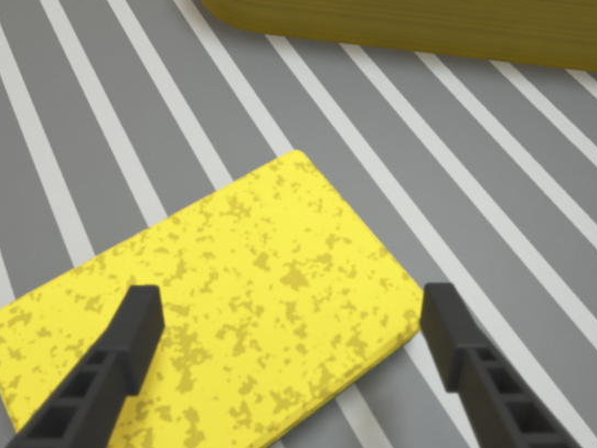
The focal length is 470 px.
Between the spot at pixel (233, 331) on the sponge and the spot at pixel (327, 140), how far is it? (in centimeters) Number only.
10
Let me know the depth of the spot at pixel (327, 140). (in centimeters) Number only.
20
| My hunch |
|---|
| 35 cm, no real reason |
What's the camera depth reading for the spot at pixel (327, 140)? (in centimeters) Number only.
20
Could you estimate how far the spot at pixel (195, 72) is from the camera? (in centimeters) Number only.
22
